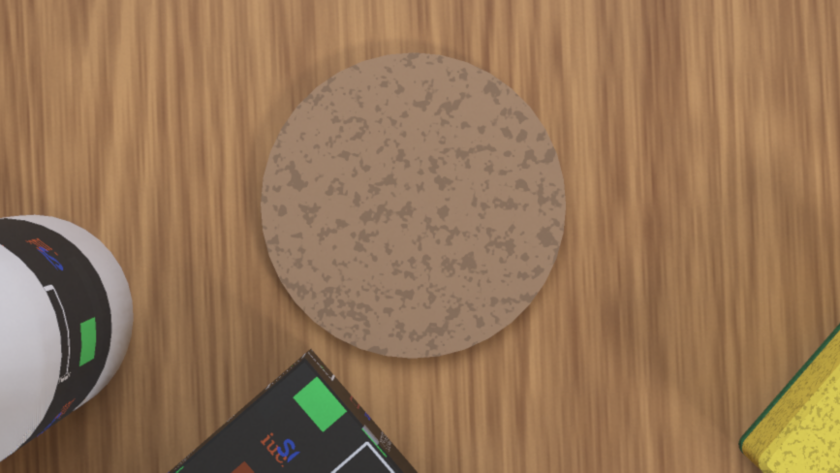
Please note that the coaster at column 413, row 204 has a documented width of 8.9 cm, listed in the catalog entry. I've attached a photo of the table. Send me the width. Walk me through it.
Real size = 8.9 cm (as stated)
There's nothing to calculate: the width is 8.9 cm.
